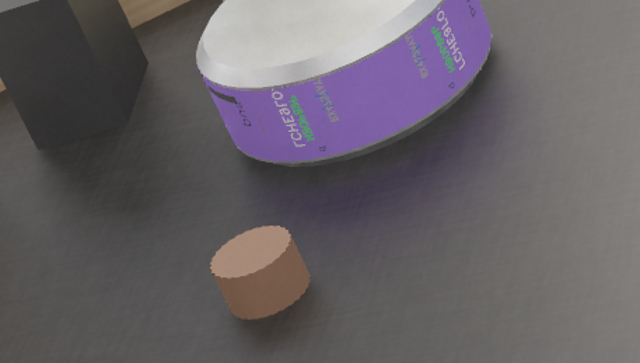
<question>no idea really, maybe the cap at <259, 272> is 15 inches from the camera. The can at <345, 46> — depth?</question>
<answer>32 inches</answer>
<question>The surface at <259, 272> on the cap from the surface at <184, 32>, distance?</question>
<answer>8 inches</answer>
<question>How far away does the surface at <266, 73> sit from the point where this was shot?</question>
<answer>32 inches</answer>
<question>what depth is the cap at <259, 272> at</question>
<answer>30 inches</answer>
